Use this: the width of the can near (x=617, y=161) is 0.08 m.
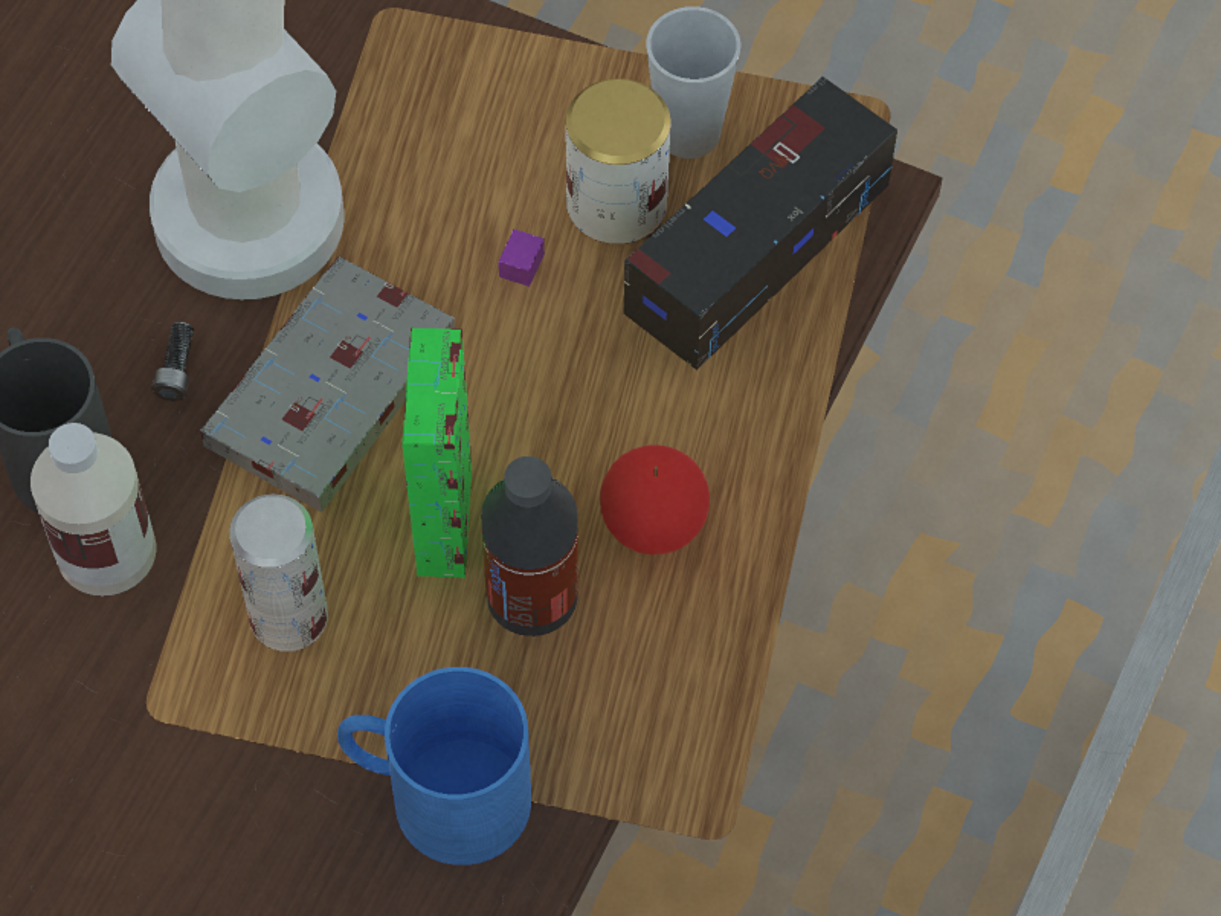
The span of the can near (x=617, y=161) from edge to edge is 0.08 m.
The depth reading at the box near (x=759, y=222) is 2.27 m.
